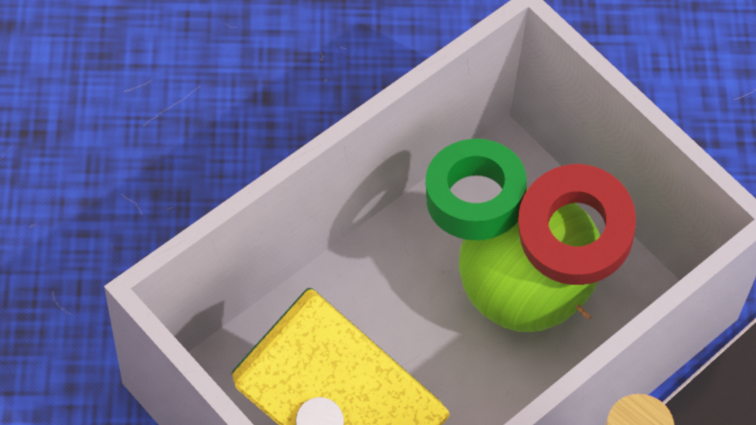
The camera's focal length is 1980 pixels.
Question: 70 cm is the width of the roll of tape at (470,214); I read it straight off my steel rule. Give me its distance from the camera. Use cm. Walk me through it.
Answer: 70 cm can't be right, so I'll go by the picture.
Real span: about 5.5 cm
Opposite edges: (426, 189), (526, 189)
Span in the image = 526 - 426 = 100 px
Depth = focal length * real span / span in the image = 1980 * 5.5 / 100 = 108.9 cm
